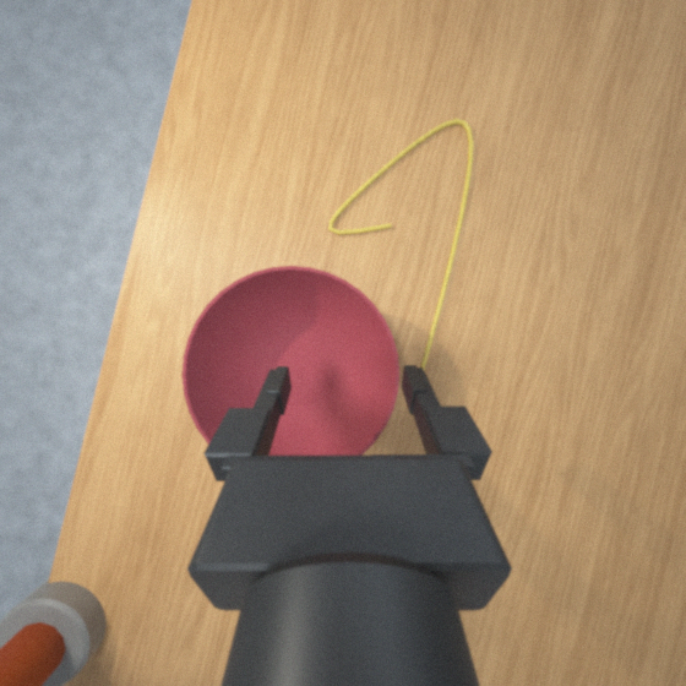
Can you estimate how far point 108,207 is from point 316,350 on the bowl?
It comes to 114.4 centimeters.
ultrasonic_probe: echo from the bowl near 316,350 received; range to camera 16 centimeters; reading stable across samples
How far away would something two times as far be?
That comes to 32 centimeters.
